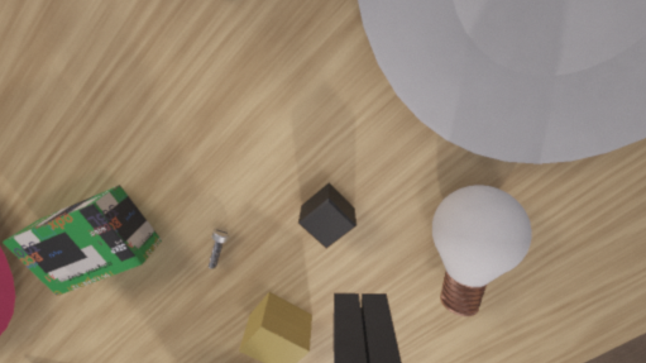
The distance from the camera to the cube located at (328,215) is 19.3 cm.
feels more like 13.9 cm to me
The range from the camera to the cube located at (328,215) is 19.3 cm.
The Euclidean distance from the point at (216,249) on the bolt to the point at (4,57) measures 16.2 cm.
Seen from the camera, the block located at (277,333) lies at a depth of 22.5 cm.
